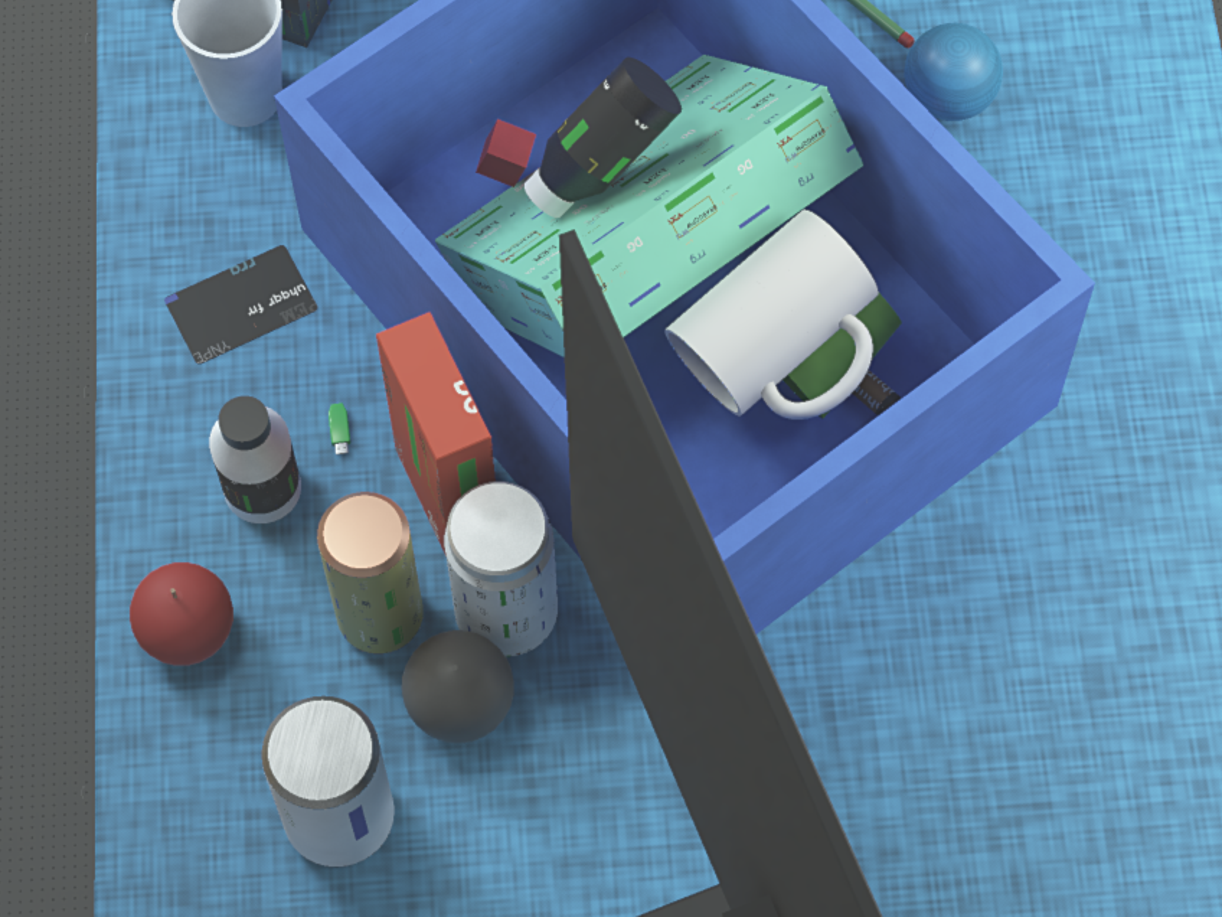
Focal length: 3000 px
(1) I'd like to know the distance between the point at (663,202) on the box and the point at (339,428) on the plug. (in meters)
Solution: Approx. 0.26 m.
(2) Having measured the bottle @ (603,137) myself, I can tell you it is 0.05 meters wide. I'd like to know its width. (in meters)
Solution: 0.05 m.
